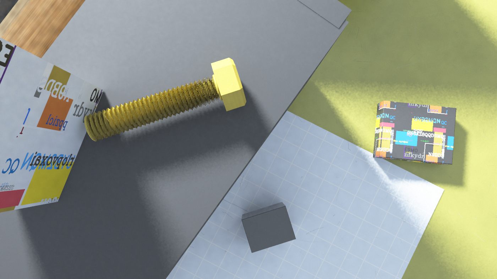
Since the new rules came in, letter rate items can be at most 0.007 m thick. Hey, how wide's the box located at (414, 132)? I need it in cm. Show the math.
Distance ≈ 52.5 cm
Endpoints: (375, 128), (454, 136)
Apparent size = √((454 - 375)² + (136 - 128)²) = 79 px
Focal length ≈ 420 px
True size = distance · apparent size / focal length = 52.5 · 79 / 420 = 9.9 cm
